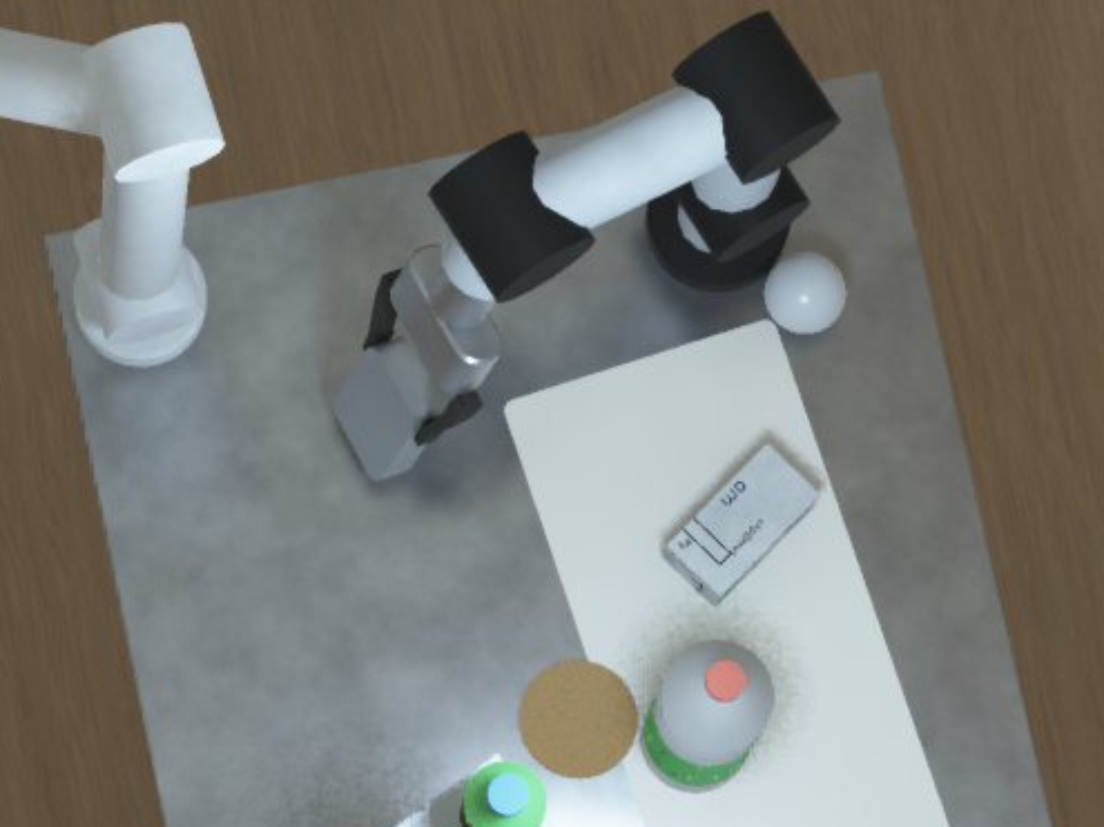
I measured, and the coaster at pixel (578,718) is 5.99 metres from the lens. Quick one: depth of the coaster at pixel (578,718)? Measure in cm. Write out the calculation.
Distance = 599.0 cm (as stated)
So the depth is 599.0 cm.
